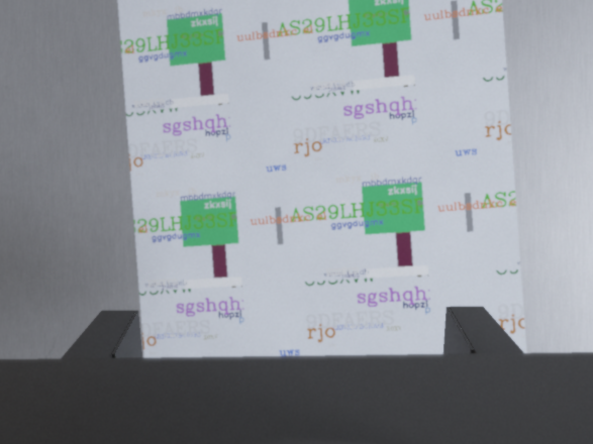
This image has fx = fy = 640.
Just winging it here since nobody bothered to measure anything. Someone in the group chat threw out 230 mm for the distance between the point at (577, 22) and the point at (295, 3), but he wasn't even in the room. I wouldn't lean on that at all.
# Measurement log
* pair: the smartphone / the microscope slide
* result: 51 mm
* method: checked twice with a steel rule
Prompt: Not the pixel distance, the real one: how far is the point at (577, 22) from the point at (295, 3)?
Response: ~148 mm

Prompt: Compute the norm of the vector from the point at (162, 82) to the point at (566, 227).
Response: ~233 mm

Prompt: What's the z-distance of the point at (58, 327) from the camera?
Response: ~370 mm

